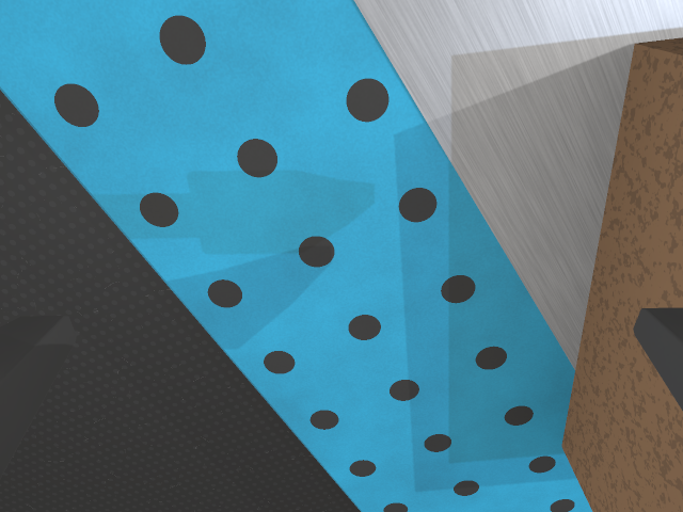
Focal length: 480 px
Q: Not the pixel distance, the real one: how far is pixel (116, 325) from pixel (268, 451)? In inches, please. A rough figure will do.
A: Around 24 in.
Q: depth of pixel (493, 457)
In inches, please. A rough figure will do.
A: Around 9 in.
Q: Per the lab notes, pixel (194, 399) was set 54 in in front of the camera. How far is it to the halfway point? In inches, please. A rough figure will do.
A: 27 in.
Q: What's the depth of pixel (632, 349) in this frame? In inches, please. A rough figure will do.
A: Around 6 in.
